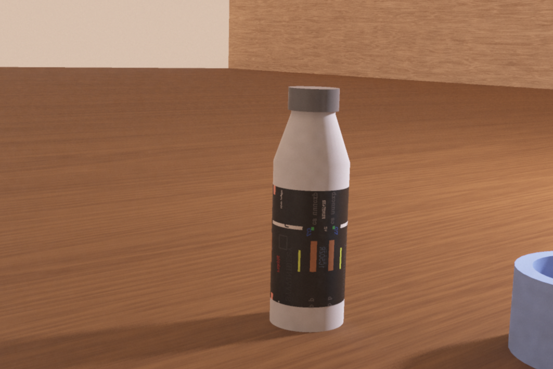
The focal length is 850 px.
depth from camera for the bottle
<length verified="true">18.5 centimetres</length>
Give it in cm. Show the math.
True span = 18.5 cm (given)
Edges: (305, 331), (314, 86)
Apparent span = sqrt((314 - 305)^2 + (331 - 86)^2) = 245 px
Distance from the camera = focal length * true span / apparent span = 850 * 18.5 / 245 = 64.2 cm
